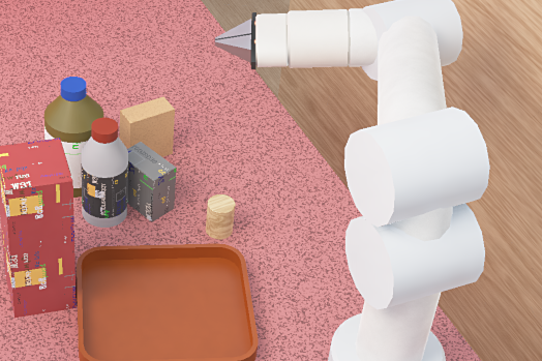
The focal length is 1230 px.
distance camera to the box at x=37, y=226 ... 1.25 metres
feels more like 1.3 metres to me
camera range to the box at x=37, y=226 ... 1.25 metres
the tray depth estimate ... 1.35 metres
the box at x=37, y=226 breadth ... 0.07 metres
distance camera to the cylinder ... 1.41 metres
